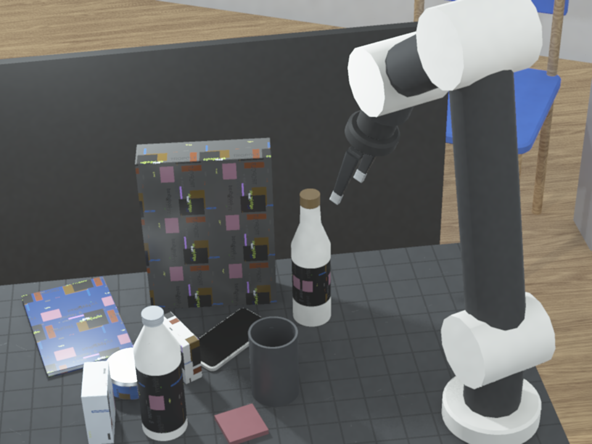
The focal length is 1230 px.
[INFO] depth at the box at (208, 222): 1.91 m.
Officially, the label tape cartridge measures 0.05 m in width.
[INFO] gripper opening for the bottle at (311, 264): 0.06 m.
